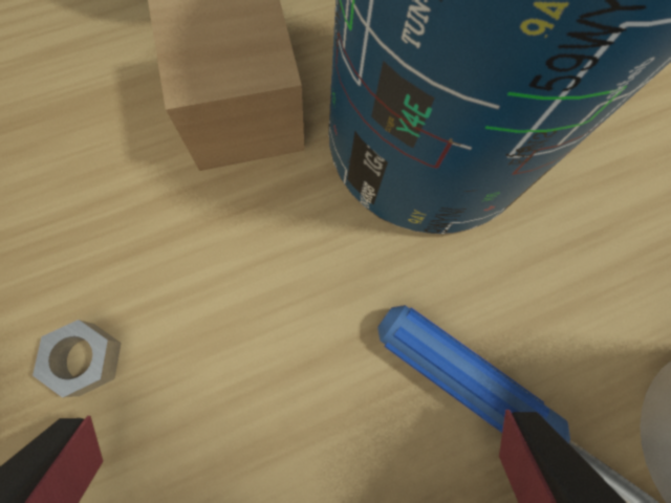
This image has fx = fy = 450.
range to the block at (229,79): 5 inches
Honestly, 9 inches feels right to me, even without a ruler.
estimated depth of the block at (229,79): 5 inches
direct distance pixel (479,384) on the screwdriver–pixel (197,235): 4 inches
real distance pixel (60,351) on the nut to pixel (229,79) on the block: 4 inches
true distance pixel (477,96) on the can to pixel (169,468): 5 inches
